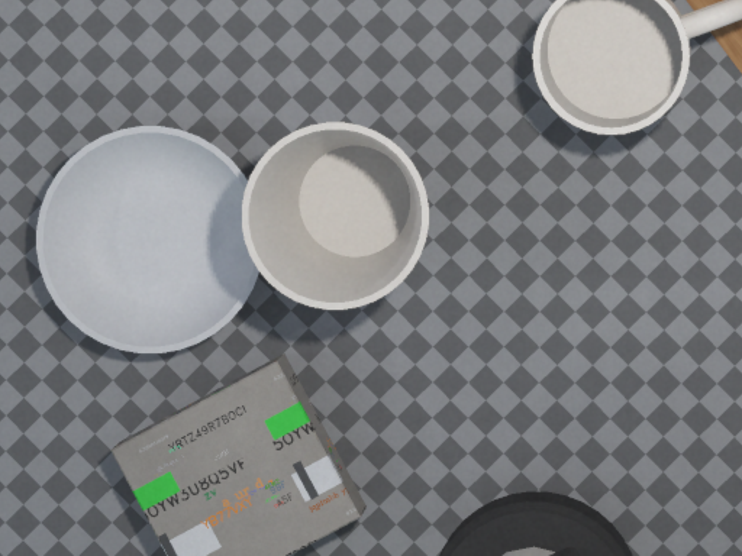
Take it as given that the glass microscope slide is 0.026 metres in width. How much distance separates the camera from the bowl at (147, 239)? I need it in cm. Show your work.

Actual span: about 9.2 cm
Edges: (38, 254), (241, 227)
Span in pixels = sqrt((241 - 38)^2 + (254 - 227)^2) = 205 px
Focal length: about 3350 px
Distance from the camera = focal length * actual span / span in pixels = 3350 * 9.2 / 205 = 150.3 cm
